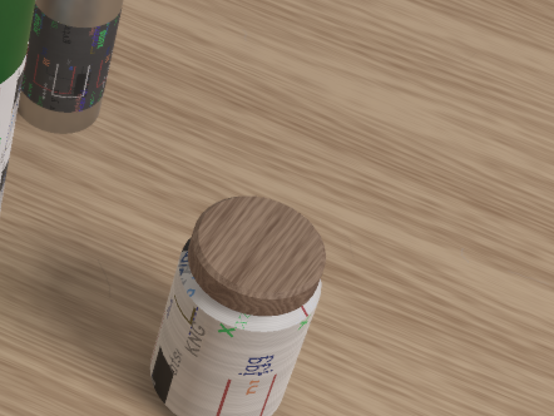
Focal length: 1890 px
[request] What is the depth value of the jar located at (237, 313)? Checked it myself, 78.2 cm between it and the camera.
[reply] The camera is 78.2 cm from the jar located at (237, 313).
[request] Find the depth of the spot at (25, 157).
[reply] Depth: 92.8 cm.
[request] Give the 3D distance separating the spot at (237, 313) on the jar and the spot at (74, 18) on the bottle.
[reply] I get 18.8 cm.
